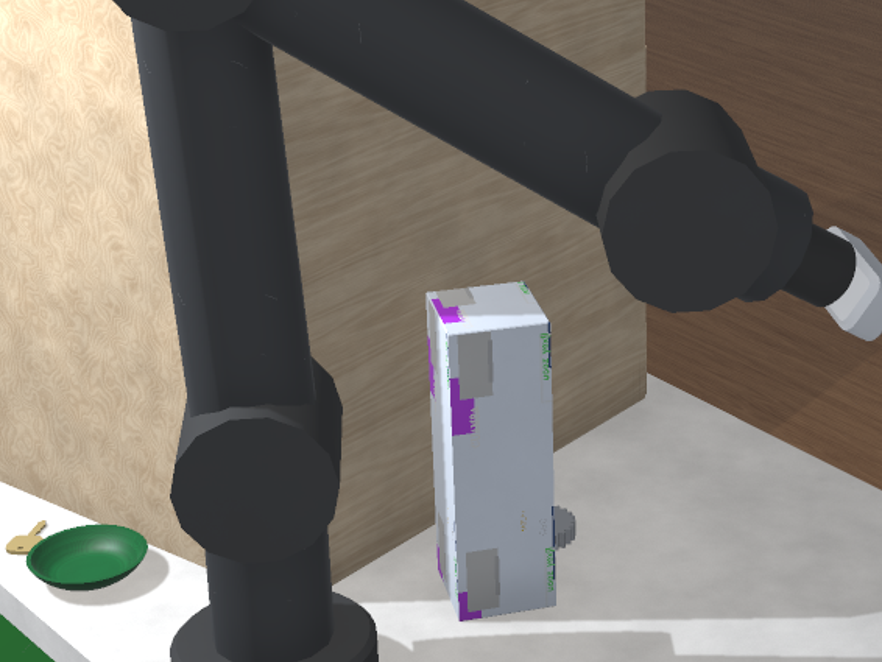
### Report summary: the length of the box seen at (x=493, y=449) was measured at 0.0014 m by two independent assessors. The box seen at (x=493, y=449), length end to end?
Roughly 0.22 m. The 0.0014 m figure must have the wrong number or unit.

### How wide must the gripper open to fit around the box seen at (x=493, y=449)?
0.08 m

